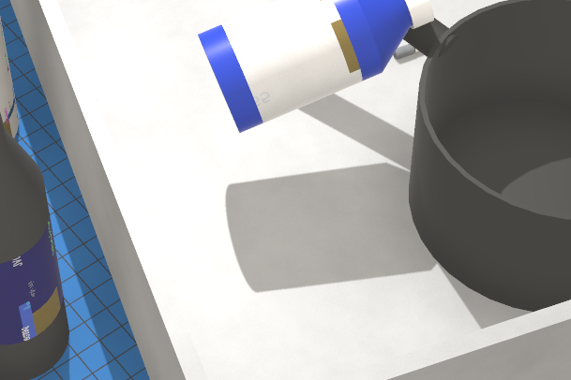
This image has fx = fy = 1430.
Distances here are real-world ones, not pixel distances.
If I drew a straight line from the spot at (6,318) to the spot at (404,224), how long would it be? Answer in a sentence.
The straight-line distance between the spot at (6,318) and the spot at (404,224) is 25.6 cm.
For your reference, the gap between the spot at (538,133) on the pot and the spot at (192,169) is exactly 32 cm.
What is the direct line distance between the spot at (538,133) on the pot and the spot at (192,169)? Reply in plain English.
Straight-line distance, the spot at (538,133) on the pot to the spot at (192,169): 32 cm.
